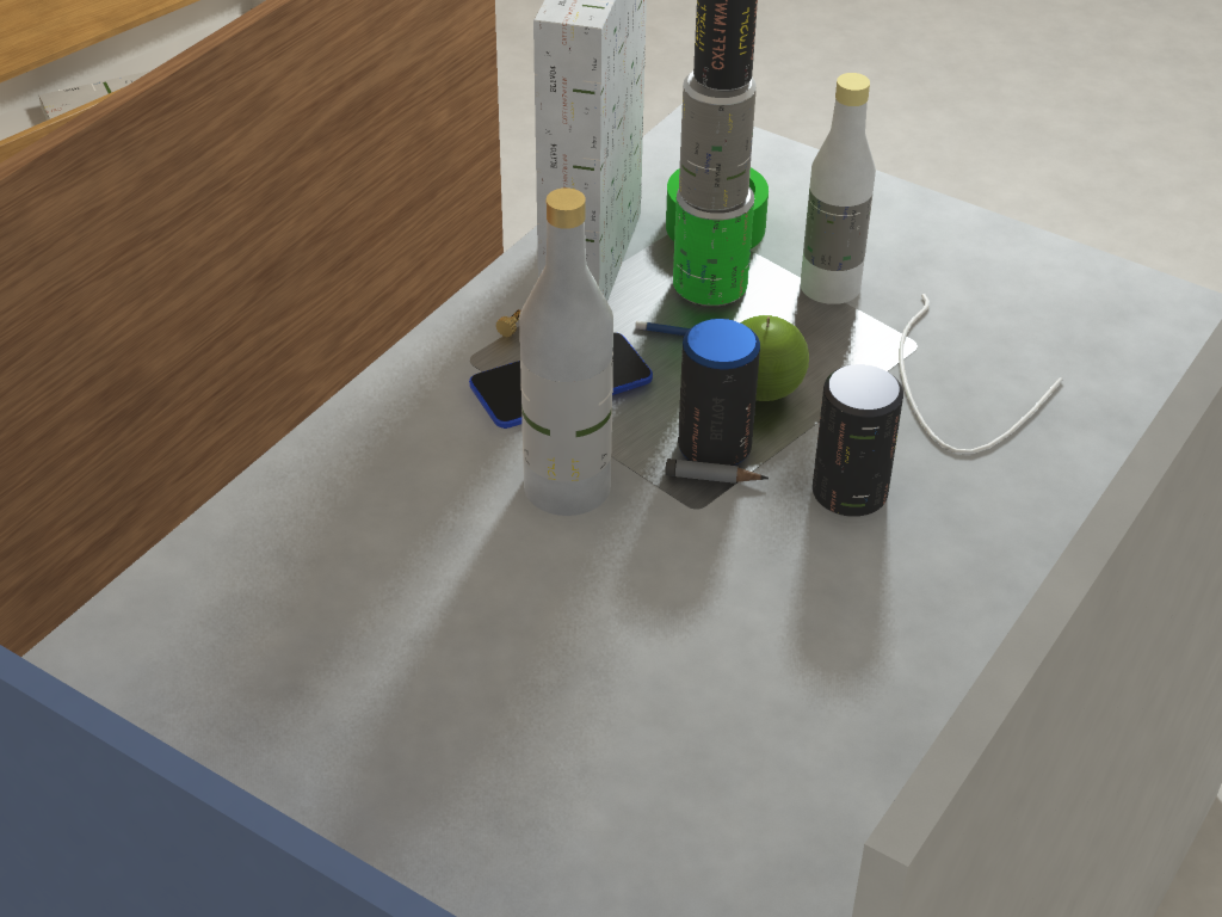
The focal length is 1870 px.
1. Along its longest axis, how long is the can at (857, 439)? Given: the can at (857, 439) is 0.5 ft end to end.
0.5 ft
